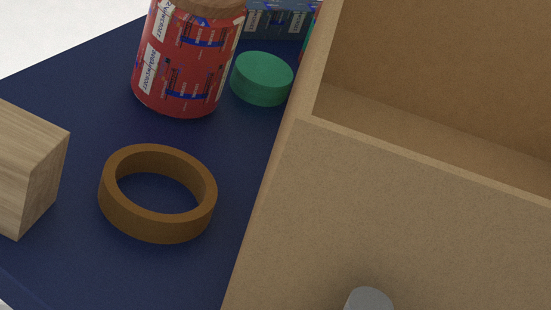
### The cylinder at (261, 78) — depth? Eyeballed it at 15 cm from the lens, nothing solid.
103.1 cm

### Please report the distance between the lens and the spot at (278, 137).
91.3 cm

